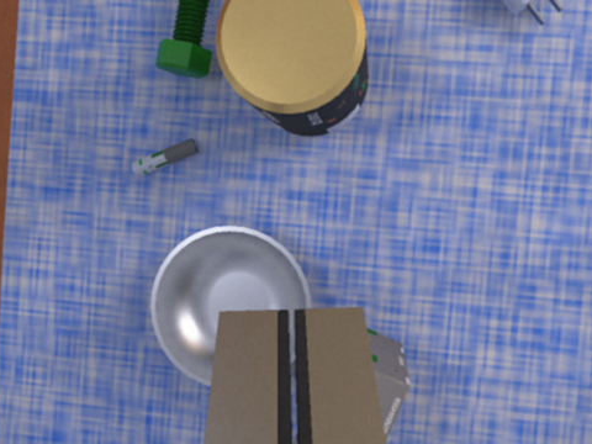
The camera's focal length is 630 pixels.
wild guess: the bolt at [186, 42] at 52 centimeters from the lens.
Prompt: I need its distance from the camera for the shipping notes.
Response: 39.2 centimeters

